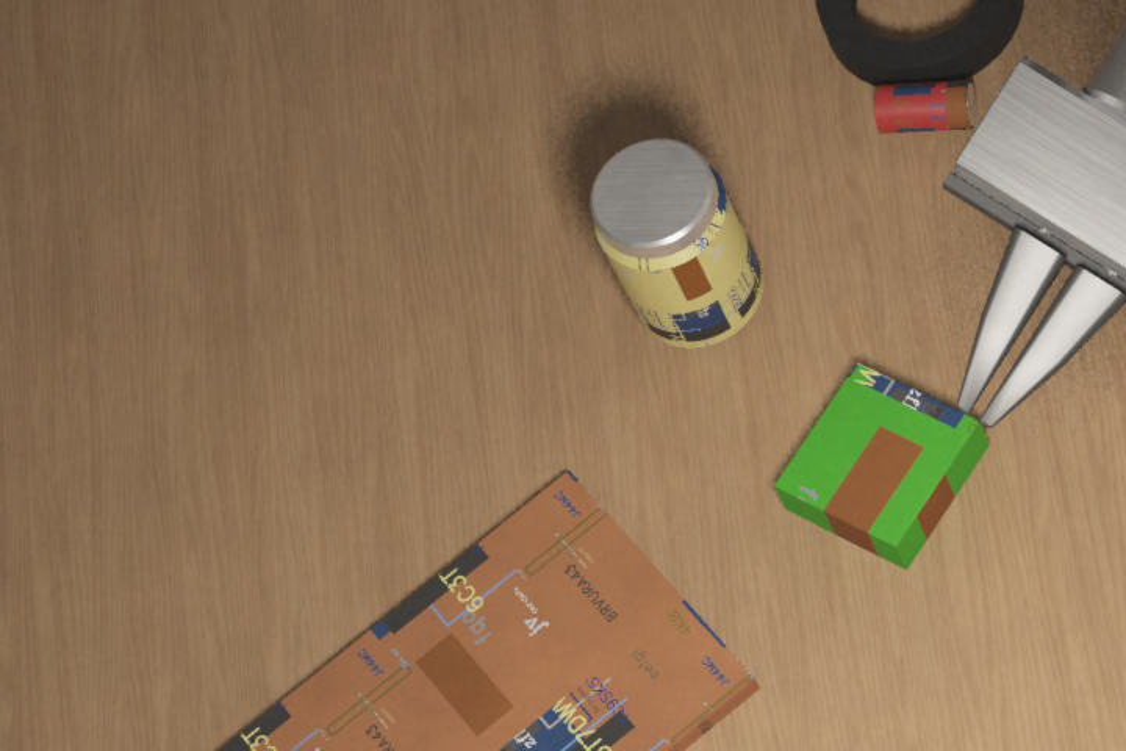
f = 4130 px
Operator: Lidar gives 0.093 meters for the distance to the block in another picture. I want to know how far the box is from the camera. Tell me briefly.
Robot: Maybe 2.08 meters.
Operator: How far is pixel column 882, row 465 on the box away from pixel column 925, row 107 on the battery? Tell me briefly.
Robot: roughly 0.21 meters
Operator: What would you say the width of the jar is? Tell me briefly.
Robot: About 0.07 meters across.
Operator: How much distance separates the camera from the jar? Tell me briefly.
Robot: Around 2.09 meters.
